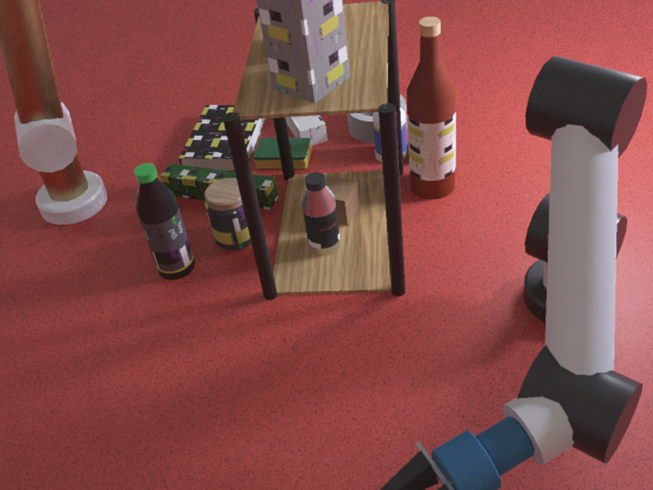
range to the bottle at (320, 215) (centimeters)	115.7
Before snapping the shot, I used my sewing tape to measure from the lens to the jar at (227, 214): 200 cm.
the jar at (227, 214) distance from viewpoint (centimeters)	200
